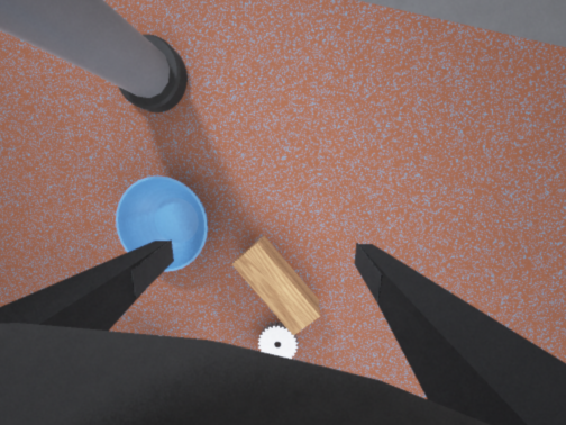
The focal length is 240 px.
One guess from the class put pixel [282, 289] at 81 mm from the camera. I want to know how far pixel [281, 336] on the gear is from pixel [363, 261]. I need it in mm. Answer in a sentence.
As the crow flies, pixel [281, 336] on the gear to pixel [363, 261] is 283 mm.

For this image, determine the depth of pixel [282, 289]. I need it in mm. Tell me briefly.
Pixel [282, 289] sits 291 mm from the camera.

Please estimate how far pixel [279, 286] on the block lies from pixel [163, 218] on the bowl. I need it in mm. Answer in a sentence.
The straight-line distance between pixel [279, 286] on the block and pixel [163, 218] on the bowl is 193 mm.

